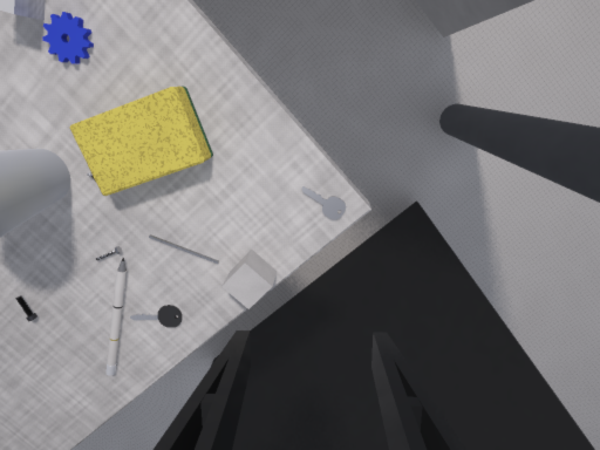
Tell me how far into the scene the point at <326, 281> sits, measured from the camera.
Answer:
1.326 metres
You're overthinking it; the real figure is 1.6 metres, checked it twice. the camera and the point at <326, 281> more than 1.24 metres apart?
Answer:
yes
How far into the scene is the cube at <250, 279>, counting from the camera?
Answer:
0.442 metres
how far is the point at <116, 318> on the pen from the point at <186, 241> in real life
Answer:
0.131 metres
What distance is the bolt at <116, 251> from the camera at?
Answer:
0.477 metres
